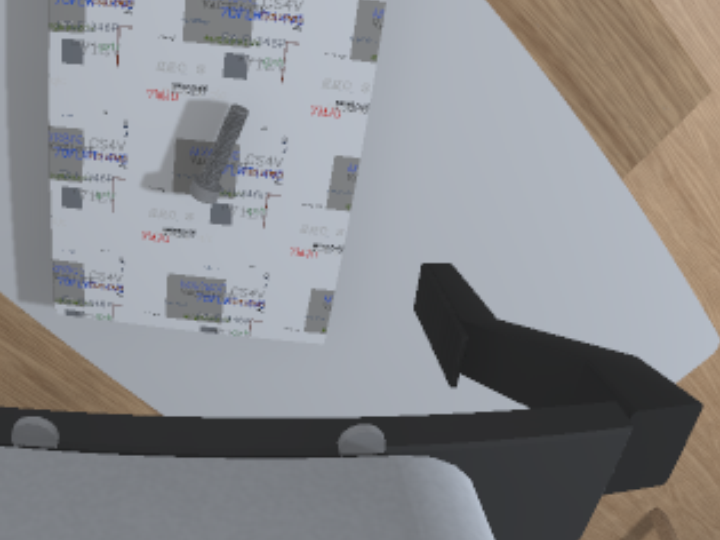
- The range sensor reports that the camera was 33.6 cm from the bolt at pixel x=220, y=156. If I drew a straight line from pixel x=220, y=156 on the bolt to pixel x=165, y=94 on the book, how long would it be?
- 4.1 cm.
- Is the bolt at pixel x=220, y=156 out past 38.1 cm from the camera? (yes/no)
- No.
